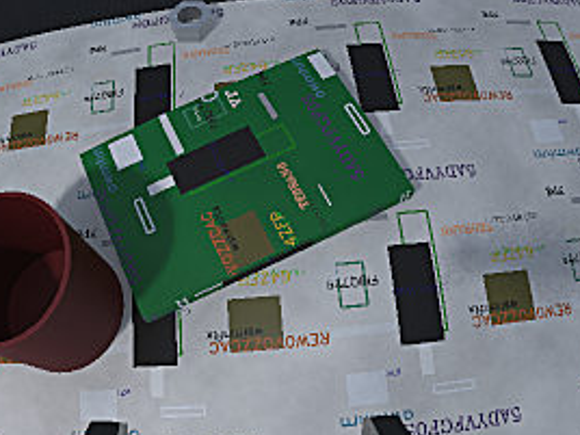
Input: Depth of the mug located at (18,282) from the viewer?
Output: Somewhere near 341 millimeters.
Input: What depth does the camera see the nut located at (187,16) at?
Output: Looks like 427 millimeters.
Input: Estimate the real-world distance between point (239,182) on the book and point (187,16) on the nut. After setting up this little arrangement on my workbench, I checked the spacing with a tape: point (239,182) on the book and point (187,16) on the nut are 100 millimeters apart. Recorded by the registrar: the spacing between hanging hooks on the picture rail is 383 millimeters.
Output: Straight line: 100 millimeters.
